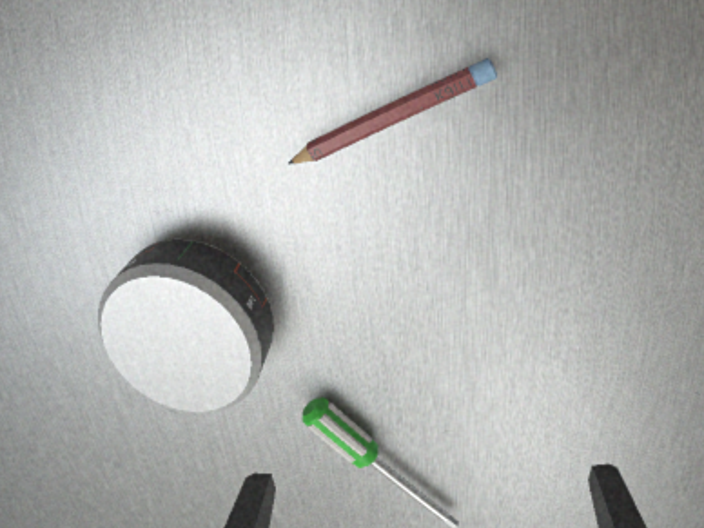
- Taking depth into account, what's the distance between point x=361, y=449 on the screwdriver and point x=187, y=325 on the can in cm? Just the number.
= 11.7
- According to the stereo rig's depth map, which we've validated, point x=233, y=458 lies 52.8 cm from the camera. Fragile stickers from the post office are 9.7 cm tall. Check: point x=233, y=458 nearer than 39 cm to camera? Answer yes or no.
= No.
